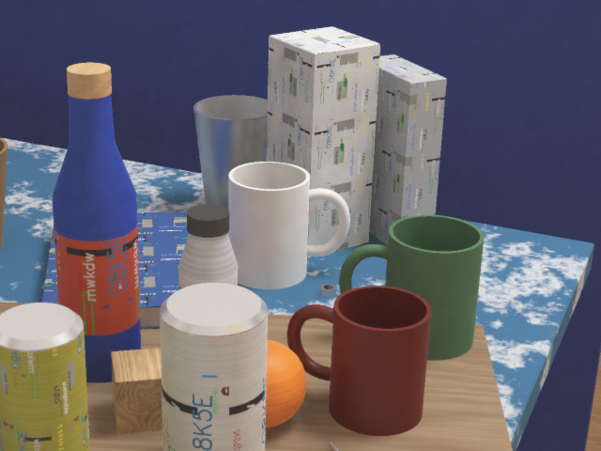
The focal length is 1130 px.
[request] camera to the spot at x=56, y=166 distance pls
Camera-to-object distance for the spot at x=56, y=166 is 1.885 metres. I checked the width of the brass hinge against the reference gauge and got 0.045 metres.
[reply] 1.885 metres
